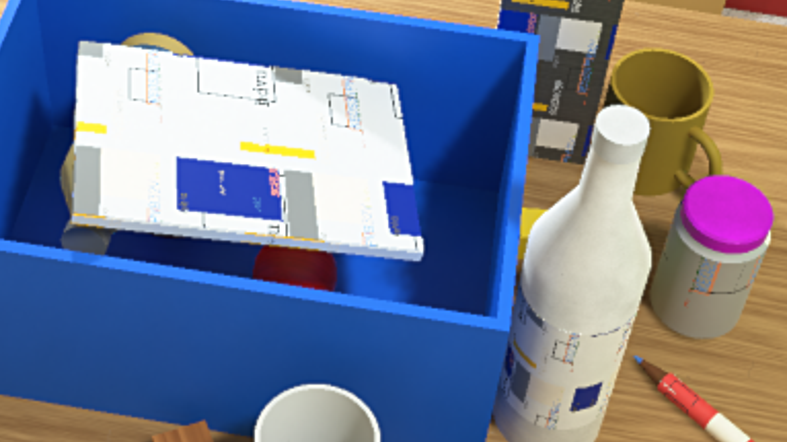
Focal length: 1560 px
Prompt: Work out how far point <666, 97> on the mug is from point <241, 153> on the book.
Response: 0.4 metres

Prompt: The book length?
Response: 0.23 metres

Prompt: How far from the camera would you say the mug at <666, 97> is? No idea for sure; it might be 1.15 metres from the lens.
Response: 1.26 metres

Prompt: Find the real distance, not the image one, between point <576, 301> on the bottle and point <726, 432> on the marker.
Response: 0.21 metres

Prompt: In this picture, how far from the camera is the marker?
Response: 1.08 metres

